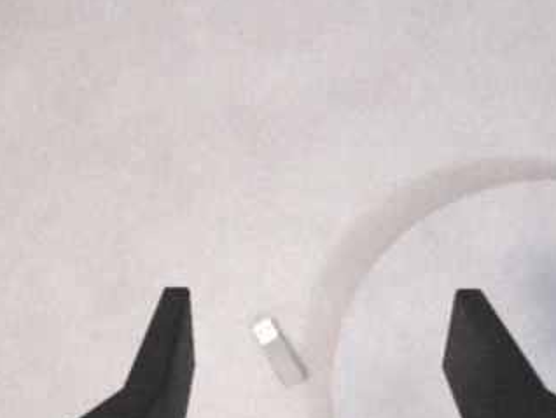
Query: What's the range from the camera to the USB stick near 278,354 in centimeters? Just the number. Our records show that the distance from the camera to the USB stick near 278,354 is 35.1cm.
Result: 35.1
